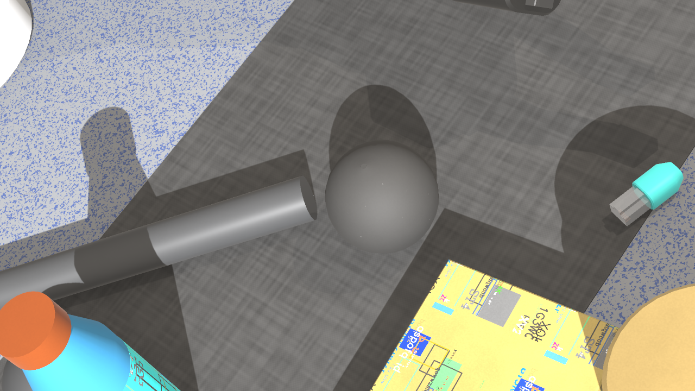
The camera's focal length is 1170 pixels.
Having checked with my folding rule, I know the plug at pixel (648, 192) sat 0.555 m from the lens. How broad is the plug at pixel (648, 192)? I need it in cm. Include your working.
Distance from the camera = 55.5 cm (as stated)
Edge pixels: (637, 179), (657, 206)
Apparent span = √((657 − 637)² + (206 − 179)²) = 34 px
Physical span = distance from the camera × apparent span ÷ focal length = 55.5 × 34 ÷ 1170 = 1.6 cm
